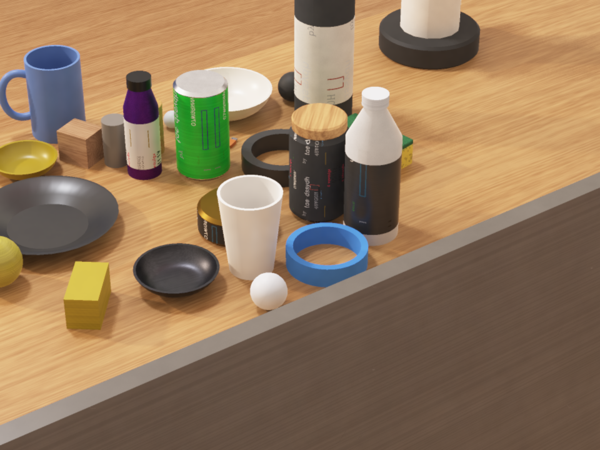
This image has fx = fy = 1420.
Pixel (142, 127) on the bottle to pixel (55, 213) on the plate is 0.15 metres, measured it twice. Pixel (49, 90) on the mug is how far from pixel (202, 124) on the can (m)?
0.22 metres
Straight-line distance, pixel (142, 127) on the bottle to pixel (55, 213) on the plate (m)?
0.15 metres
